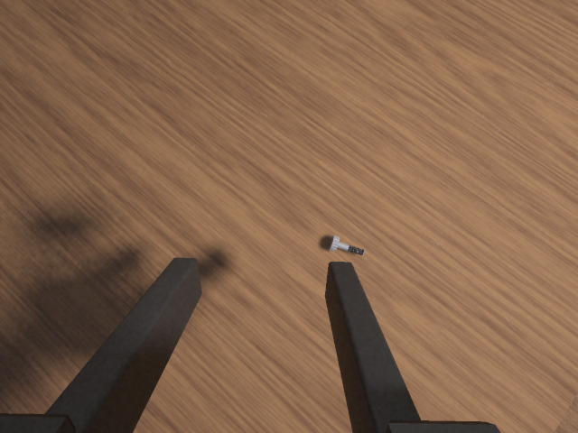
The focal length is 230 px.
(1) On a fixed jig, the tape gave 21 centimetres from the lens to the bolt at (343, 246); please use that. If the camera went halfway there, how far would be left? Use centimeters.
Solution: 10.5 centimeters
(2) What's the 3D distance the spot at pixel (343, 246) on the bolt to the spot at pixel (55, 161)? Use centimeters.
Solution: about 30.6 centimeters
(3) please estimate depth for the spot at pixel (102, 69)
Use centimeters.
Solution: about 25.7 centimeters
